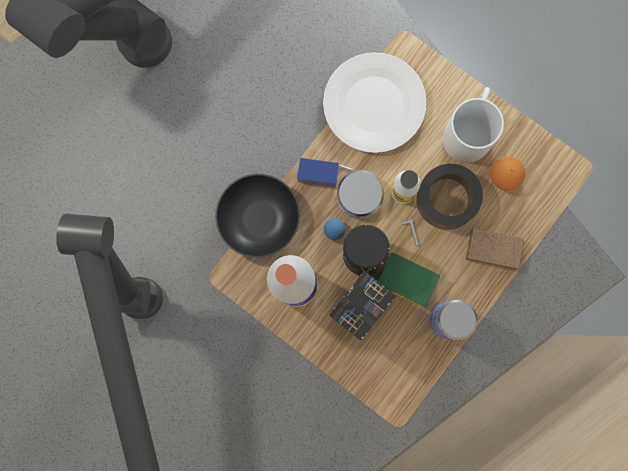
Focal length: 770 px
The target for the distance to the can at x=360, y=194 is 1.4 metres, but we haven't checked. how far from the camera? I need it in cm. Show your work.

Actual size ≈ 8.3 cm
Edges: (337, 194), (383, 194)
Size in the image = 383 − 337 = 46 px
Depth = focal length × actual size / size in the image = 770 × 8.3 / 46 = 138.9 cm
